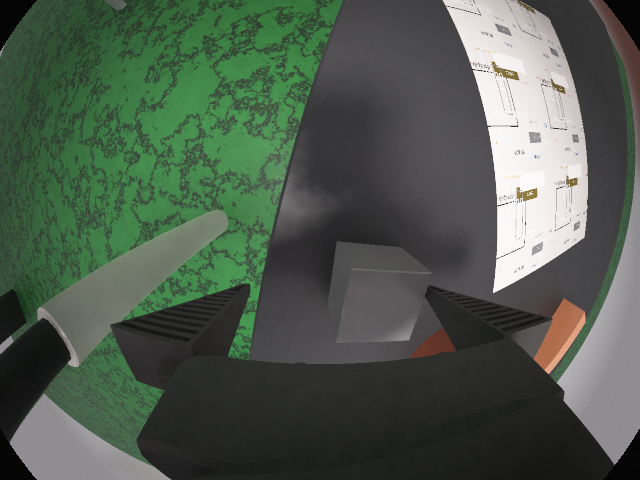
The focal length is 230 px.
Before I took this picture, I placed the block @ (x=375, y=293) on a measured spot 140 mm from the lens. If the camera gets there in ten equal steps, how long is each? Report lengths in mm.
That comes to 14 mm.
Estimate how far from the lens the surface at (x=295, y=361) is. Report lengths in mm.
The depth is 223 mm.
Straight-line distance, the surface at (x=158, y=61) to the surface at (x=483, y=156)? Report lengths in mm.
Straight line: 1546 mm.
